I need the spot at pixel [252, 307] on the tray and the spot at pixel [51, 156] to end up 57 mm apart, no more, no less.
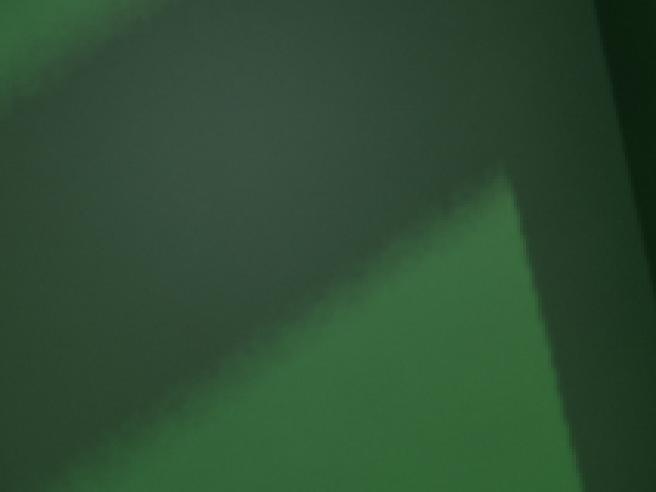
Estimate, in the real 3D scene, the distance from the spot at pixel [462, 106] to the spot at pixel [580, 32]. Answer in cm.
About 3.1 centimeters.

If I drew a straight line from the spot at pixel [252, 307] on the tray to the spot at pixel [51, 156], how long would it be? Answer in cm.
About 6 centimeters.

